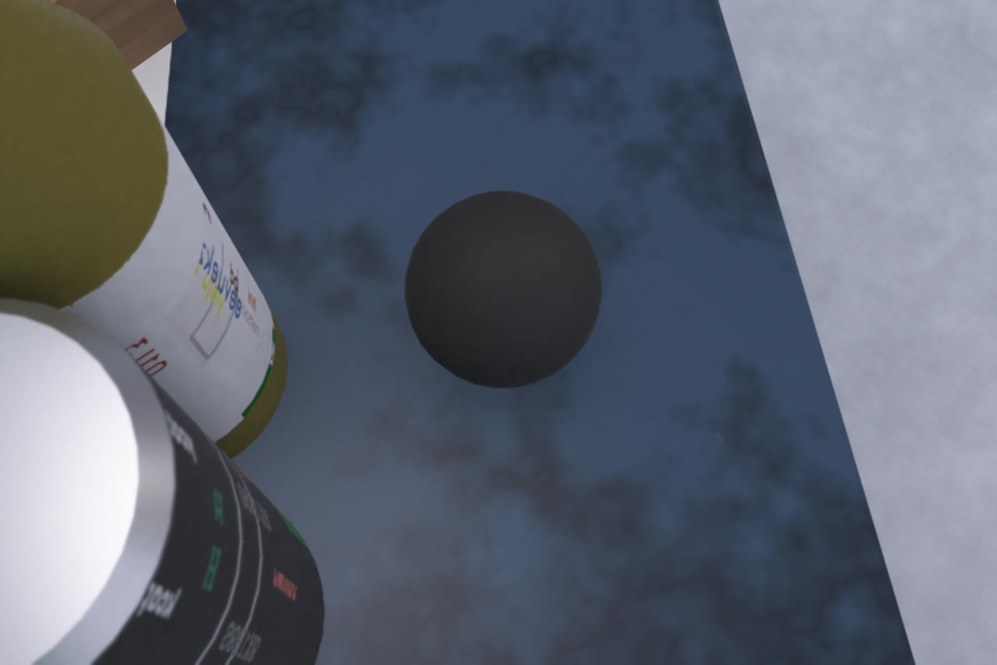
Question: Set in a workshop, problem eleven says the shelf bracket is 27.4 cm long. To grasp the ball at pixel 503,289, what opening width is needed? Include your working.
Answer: Distance from the camera: about 26.6 cm
Opposite edges: (415, 333), (591, 245)
Span in the image = sqrt((591 - 415)^2 + (333 - 245)^2) = 197 px
Focal length: about 1130 px
Real span = distance from the camera * span in the image / focal length = 26.6 * 197 / 1130 = 4.6 cm
